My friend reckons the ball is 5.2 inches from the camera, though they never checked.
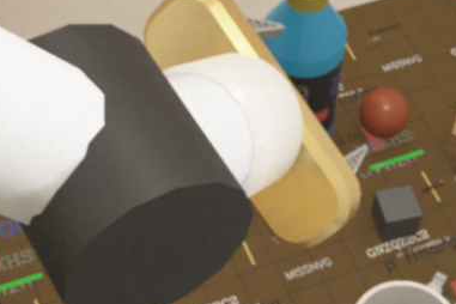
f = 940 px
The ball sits 28.6 inches from the camera.
